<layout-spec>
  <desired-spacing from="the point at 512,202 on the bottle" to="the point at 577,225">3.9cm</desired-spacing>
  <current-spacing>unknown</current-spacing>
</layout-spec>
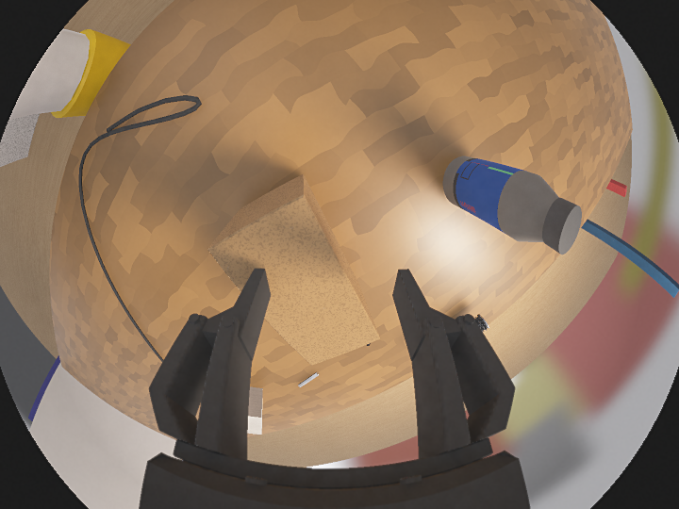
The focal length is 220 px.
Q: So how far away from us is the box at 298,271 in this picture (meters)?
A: 0.107 metres.
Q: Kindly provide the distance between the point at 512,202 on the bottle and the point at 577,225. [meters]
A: 0.047 metres.
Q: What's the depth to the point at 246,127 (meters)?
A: 0.127 metres.
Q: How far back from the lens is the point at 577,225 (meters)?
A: 0.074 metres.
